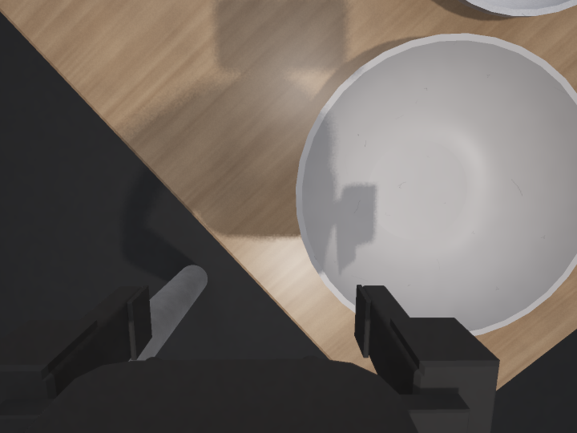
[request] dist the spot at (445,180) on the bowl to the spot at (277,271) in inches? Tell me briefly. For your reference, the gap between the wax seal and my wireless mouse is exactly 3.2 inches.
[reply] Estimated: 4.5 inches.
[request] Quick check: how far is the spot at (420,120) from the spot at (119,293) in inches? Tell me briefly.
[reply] roughly 6.9 inches
